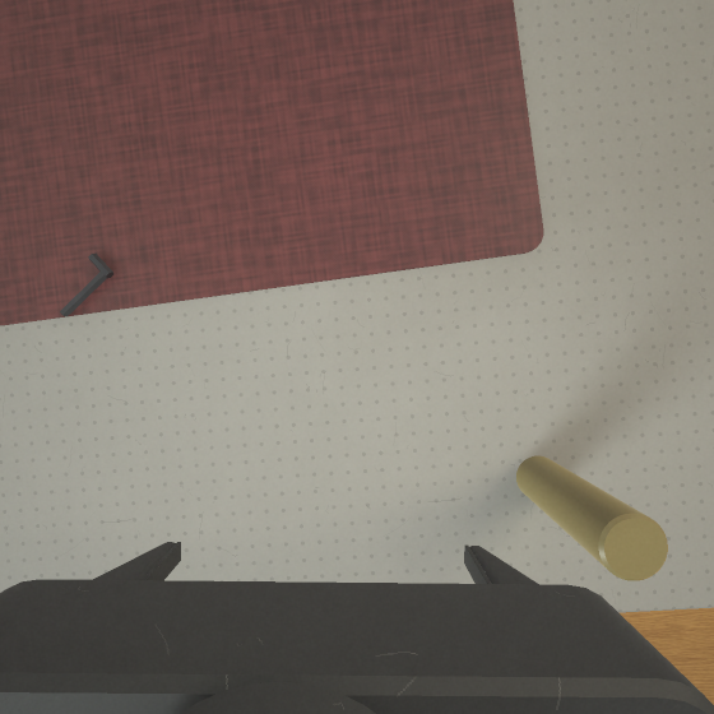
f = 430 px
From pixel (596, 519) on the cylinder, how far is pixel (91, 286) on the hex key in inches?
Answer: Approximately 10.1 inches
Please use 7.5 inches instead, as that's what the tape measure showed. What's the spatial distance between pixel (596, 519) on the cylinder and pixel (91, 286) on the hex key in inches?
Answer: 7.5 inches
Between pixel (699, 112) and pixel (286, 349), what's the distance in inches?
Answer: Approximately 7.3 inches
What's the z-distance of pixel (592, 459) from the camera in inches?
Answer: Approximately 6.5 inches
